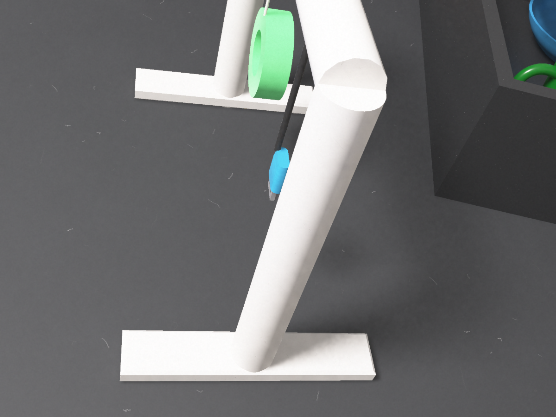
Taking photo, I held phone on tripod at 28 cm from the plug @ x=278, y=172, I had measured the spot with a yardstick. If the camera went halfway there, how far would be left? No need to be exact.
14 cm.
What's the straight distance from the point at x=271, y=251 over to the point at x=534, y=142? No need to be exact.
22 cm.
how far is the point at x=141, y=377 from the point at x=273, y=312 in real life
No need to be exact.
7 cm.
